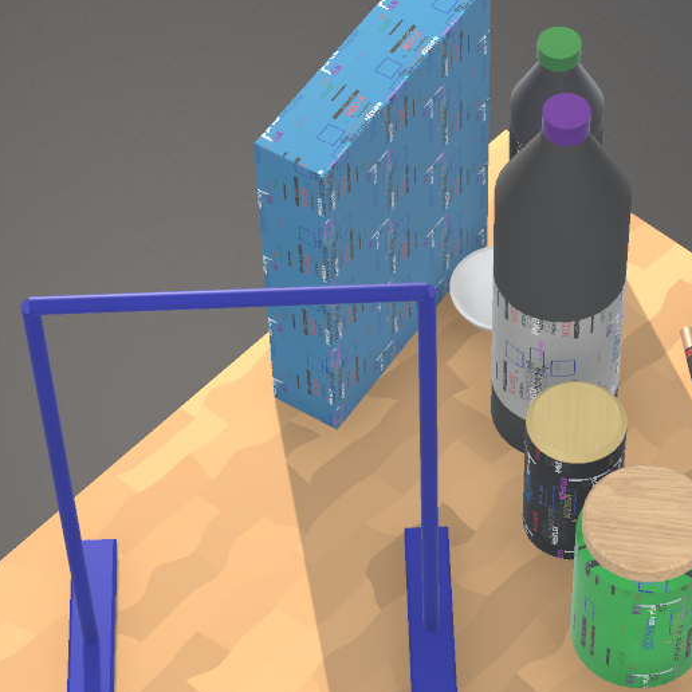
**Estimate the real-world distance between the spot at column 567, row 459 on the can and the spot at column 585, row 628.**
0.11 m

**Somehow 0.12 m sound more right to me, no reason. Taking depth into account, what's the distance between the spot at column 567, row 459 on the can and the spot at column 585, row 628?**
0.11 m

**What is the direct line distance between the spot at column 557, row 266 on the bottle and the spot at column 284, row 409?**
0.28 m

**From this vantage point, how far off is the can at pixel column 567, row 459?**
1.95 m

